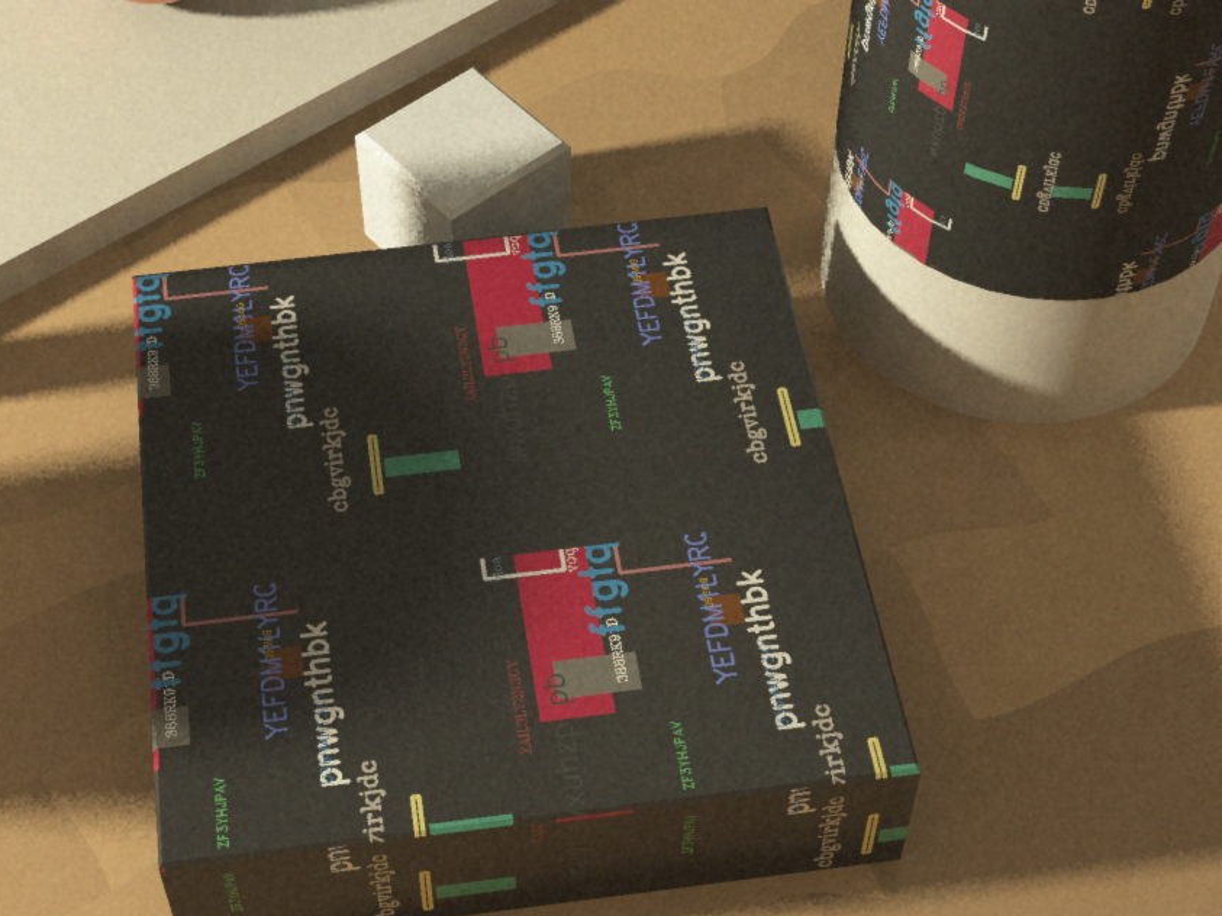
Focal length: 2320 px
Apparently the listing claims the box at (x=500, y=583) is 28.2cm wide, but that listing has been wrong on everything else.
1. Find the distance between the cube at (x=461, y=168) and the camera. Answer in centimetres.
approximately 50.9cm
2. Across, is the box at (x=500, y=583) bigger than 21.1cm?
no
